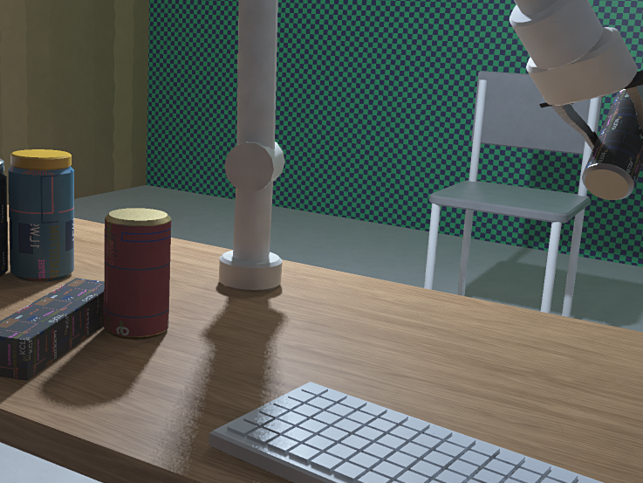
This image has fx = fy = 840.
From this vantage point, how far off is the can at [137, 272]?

81.4 cm.

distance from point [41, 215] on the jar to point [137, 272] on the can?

22.7 cm.

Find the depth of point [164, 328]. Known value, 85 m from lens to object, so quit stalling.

I think there's been a mix-up: it looks like 85 cm, not 85 m.

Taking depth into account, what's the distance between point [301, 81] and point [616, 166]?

372.7 cm.

